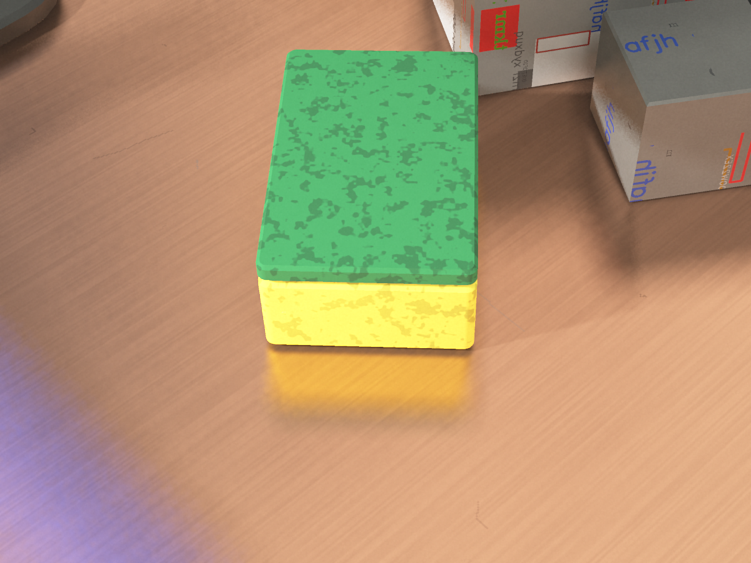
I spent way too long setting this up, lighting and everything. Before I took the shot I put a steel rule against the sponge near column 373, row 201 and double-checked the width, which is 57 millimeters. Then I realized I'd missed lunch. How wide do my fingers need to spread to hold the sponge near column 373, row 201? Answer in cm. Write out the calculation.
Physical span = 5.7 cm, as given
Answer: 5.7 cm
